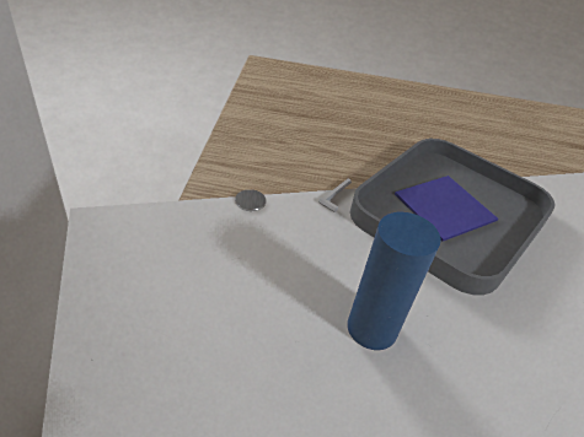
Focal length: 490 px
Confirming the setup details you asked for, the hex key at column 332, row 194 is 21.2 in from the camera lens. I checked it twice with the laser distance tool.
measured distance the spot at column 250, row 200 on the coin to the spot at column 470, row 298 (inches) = 9.3
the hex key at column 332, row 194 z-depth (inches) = 21.2
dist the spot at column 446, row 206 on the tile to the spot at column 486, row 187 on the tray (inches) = 2.9
